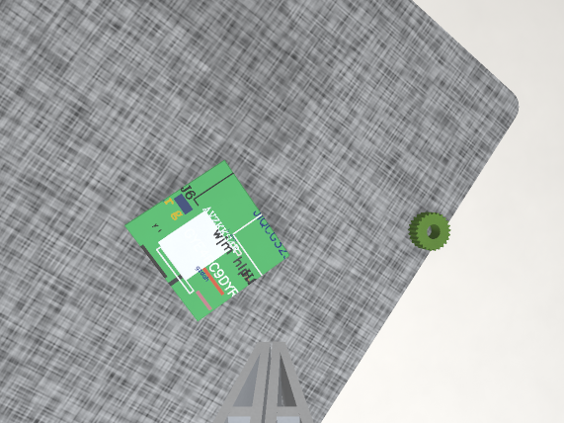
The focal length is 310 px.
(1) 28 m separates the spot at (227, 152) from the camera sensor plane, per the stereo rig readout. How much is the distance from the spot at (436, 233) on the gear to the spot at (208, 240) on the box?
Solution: 22 centimeters
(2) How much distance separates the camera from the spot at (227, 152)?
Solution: About 28 centimeters, going by the photo. Is 28 m a typo?
